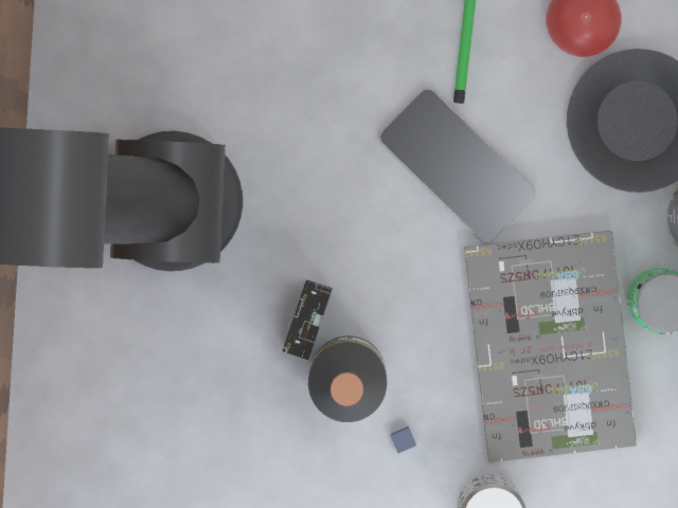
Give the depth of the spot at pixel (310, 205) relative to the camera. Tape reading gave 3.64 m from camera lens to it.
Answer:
That's 3.64 m.
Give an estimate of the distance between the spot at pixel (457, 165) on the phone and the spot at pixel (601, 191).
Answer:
It comes to 0.15 m.
